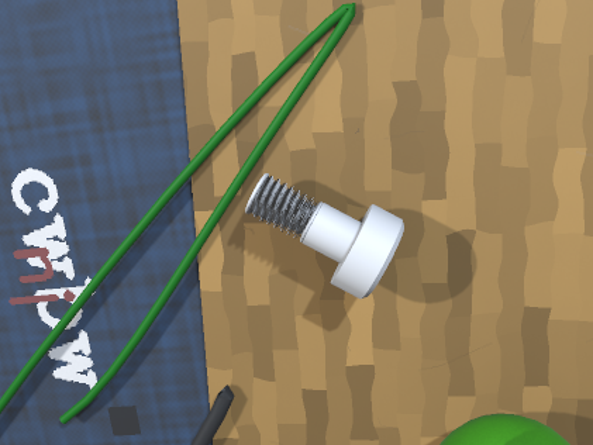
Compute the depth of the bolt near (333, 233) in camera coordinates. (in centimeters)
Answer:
21.9 cm
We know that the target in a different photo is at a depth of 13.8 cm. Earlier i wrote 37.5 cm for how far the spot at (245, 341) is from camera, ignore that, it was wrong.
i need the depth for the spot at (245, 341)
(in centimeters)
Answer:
25.9 cm
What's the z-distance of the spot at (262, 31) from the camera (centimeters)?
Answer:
23 cm
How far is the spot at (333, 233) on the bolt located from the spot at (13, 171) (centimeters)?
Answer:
12.9 cm
